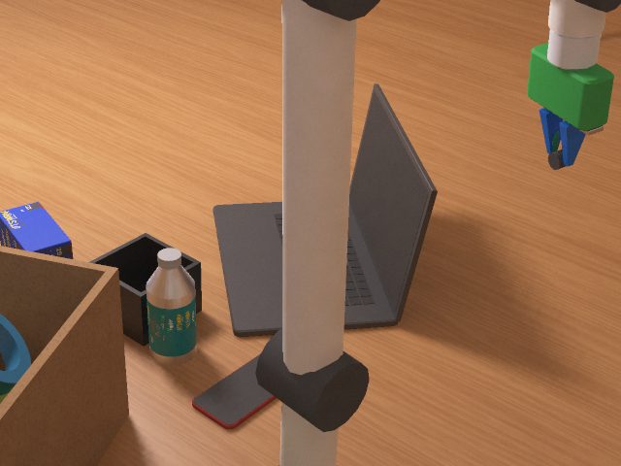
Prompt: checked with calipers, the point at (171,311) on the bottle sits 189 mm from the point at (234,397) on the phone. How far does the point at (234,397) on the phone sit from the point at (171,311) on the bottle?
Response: 189 mm

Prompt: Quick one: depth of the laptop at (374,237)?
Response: About 2134 mm

